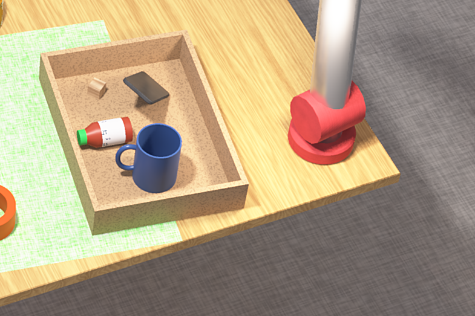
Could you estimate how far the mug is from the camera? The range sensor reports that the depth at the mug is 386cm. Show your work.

Distance from the camera = 386.0 cm (from the question)
There's nothing to calculate: the depth is 386.0 cm.
